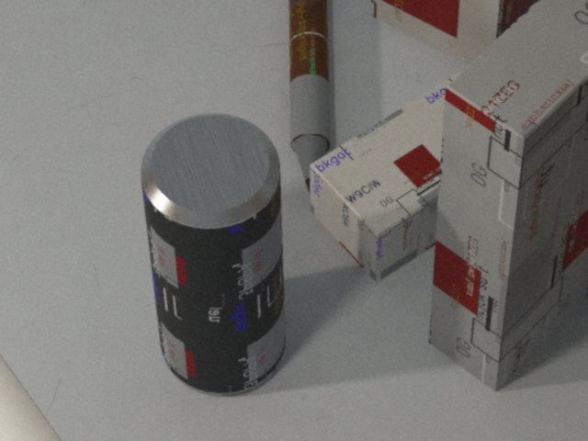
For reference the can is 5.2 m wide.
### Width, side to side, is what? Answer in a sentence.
That 5.2 m doesn't fit this picture. I'd estimate 5.2cm.

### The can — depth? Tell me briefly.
Estimated at 89.8cm.

